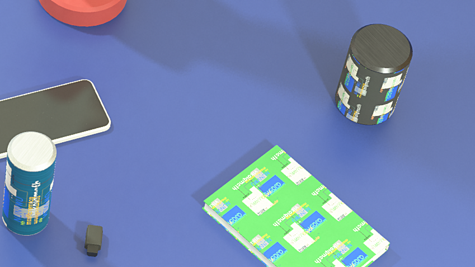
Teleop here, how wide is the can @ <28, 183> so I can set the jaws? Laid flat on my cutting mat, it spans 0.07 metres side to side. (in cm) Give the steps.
Real size = 7.0 cm, as given
There's nothing to calculate: the width is 7.0 cm.
